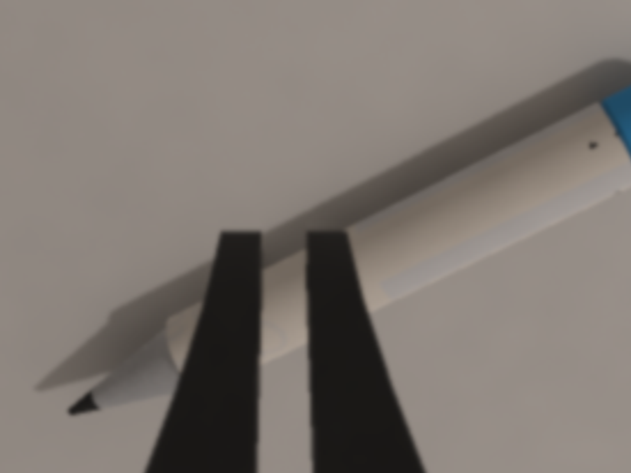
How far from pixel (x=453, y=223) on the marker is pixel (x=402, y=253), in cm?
1

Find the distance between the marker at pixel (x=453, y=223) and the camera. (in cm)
18.4

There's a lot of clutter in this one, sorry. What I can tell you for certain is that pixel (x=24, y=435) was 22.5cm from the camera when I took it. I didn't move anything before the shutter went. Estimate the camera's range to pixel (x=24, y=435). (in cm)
22.5

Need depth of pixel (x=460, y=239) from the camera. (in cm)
18.5

